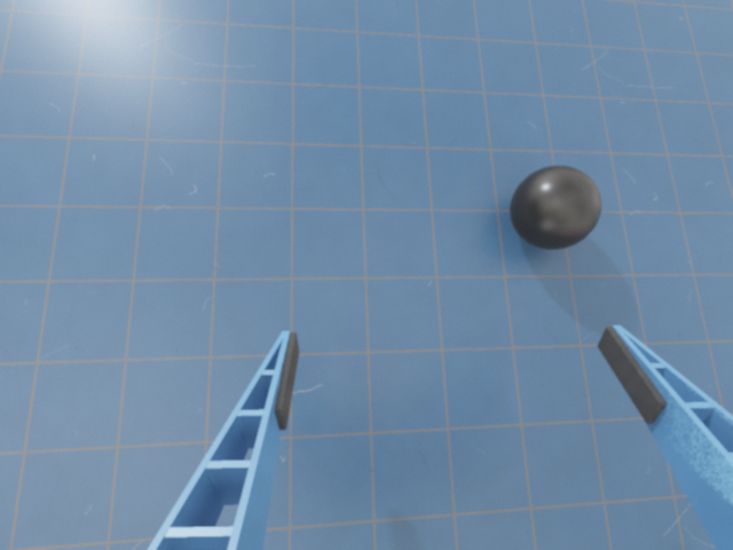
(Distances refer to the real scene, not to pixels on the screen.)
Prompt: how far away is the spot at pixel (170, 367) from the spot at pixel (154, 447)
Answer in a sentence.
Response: They're about 0.033m apart.

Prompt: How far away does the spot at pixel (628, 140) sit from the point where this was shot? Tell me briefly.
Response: About 0.229m.

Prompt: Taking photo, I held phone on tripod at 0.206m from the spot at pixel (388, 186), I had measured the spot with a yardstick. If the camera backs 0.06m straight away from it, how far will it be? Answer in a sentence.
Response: Going by the figure you gave, it's 0.266m.

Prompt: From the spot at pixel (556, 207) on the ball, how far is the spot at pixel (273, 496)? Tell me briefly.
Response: 0.173m

